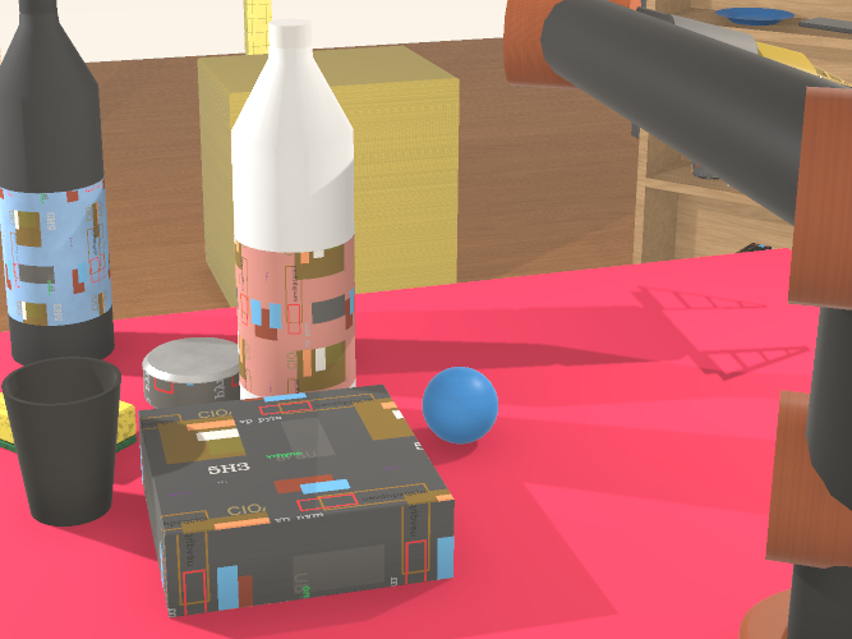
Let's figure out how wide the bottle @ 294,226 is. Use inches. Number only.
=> 3.3
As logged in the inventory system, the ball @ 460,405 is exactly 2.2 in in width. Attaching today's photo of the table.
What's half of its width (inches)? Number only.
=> 1.1
